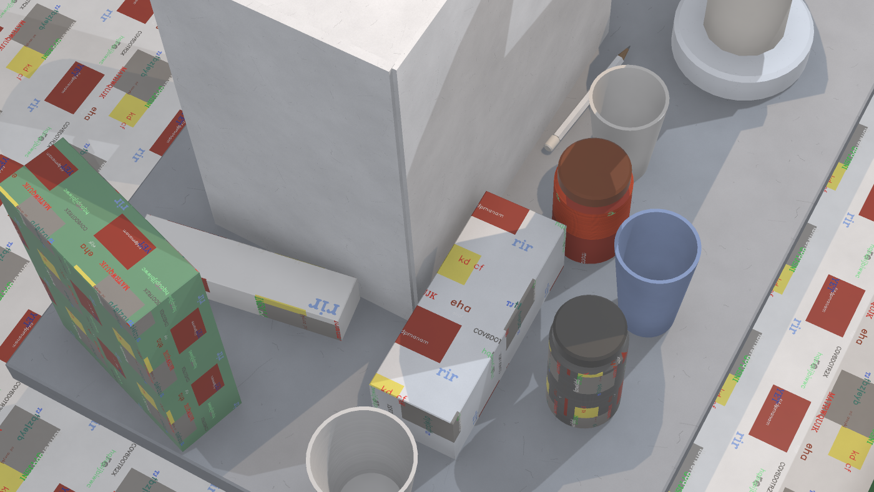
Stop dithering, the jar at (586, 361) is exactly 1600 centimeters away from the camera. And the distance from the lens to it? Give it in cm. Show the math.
1600 centimeters can't be right, so I'll go by the picture.
Actual span ~ 5.8 cm
Opposite edges: (547, 359), (625, 363)
Span in pixels = sqrt((625 - 547)**2 + (363 - 359)**2) = 78 px
Focal length ~ 1650 px
Depth = focal length * actual span / span in pixels = 1650 * 5.8 / 78 = 122.7 cm
